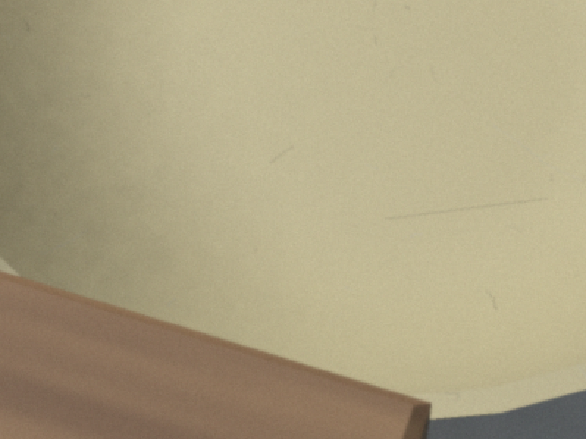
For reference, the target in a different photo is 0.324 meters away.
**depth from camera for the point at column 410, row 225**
0.237 meters from the camera.

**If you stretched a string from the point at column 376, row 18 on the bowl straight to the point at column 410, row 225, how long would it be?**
Somewhere around 0.033 meters.

